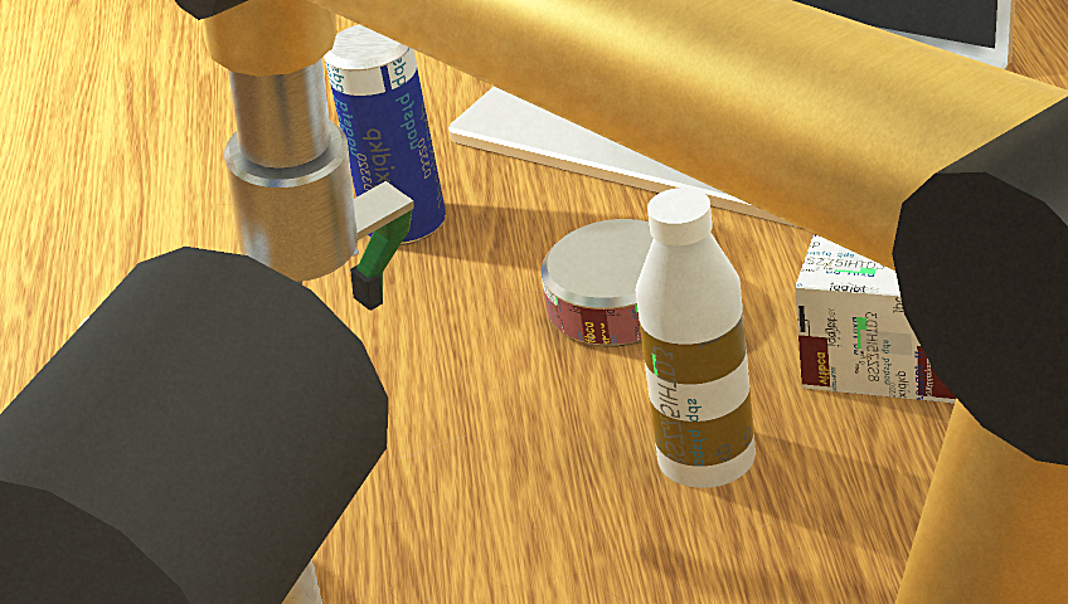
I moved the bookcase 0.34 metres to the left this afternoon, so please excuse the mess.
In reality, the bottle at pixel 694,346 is 0.05 metres wide.
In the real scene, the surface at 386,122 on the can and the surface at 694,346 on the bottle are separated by 0.3 metres, point to point.
